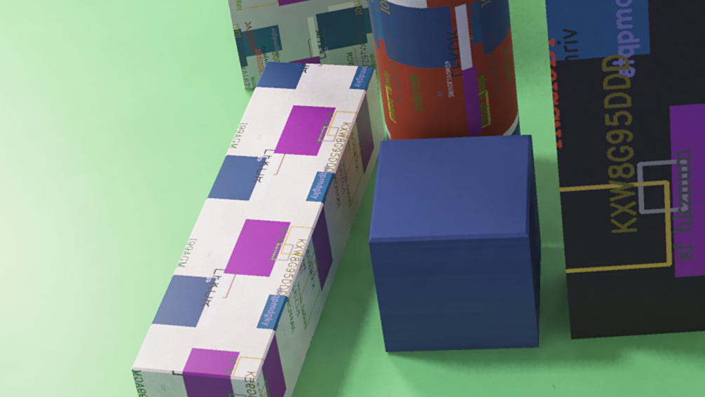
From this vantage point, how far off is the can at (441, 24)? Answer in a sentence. The camera is 31 inches from the can at (441, 24).
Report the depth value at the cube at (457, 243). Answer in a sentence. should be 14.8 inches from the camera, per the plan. The cube at (457, 243) sits about 30.4 inches away.
